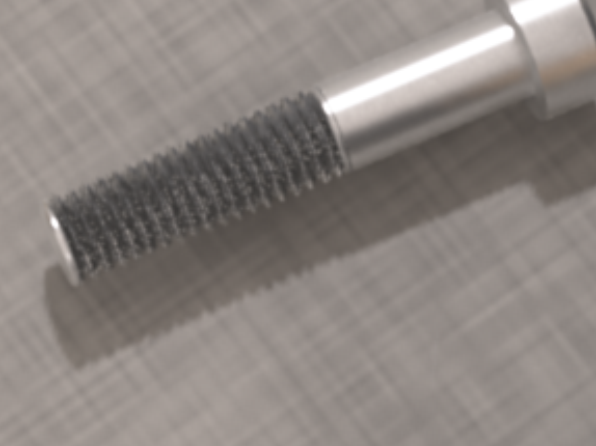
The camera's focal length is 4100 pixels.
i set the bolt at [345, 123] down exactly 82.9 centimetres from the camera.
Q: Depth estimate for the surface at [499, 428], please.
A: 83.4 centimetres
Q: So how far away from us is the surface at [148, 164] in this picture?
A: 82.8 centimetres
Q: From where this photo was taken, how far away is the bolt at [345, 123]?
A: 82.9 centimetres
